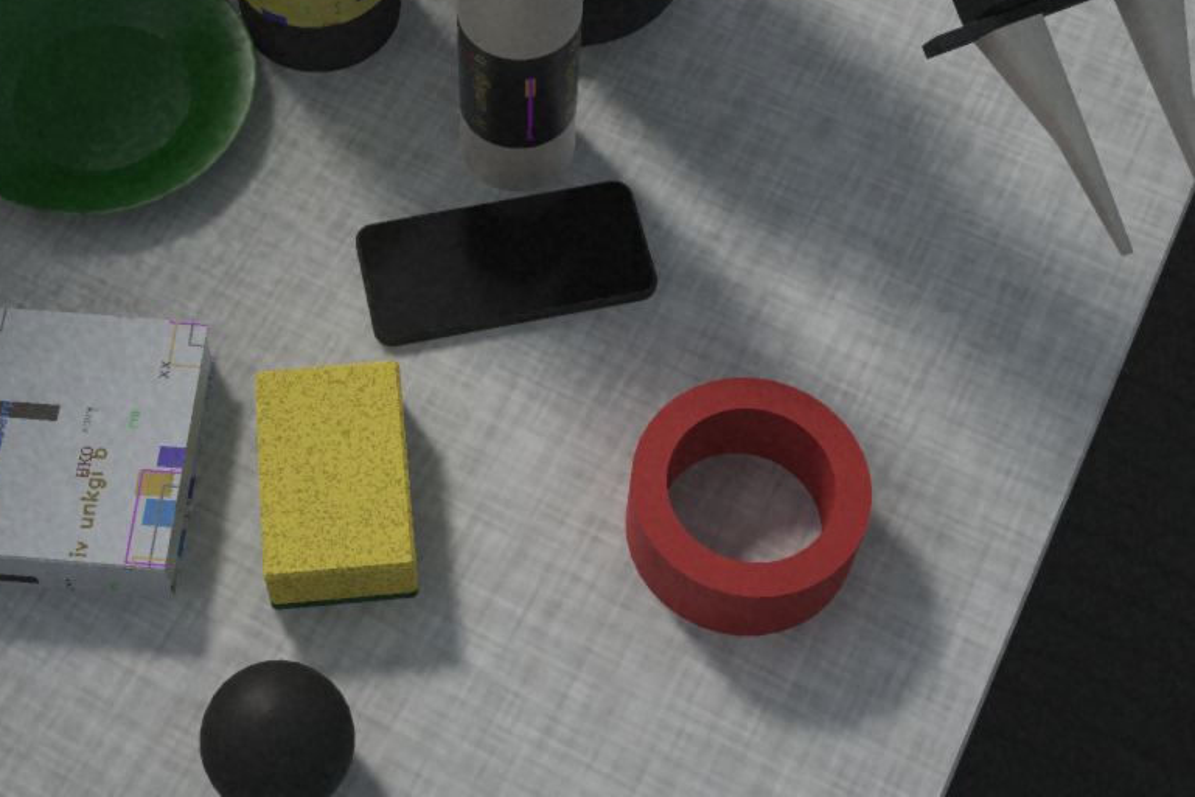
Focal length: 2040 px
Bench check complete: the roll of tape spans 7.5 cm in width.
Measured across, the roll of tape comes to 7.5 cm.
